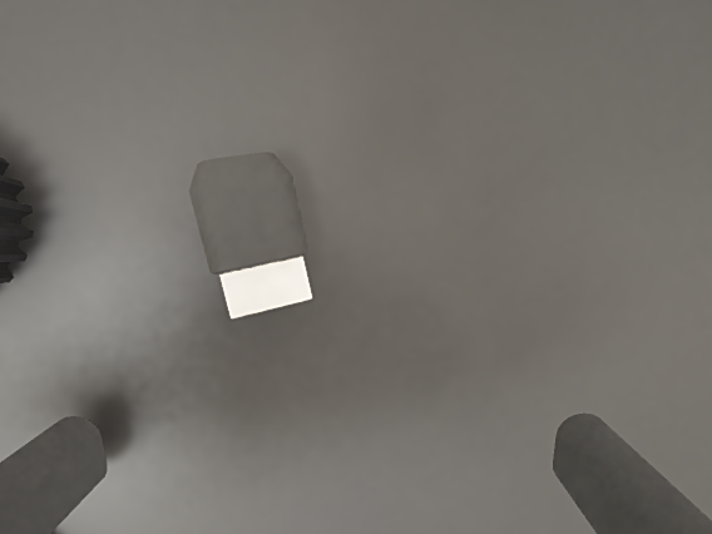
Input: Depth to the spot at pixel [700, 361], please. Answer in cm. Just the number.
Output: 14.9
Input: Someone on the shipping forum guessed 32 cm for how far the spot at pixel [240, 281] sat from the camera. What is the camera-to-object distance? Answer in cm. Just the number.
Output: 8.4
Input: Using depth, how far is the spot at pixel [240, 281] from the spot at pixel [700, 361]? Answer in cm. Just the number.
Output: 19.7
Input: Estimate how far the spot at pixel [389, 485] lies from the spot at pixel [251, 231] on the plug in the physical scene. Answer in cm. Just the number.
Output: 9.4
